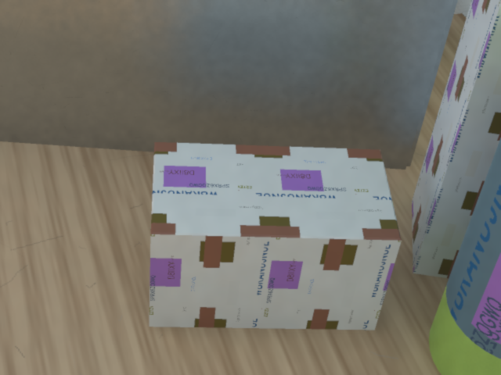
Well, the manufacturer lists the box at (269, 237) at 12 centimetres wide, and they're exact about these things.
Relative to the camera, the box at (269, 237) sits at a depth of 43 centimetres.
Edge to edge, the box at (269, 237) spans 12 centimetres.
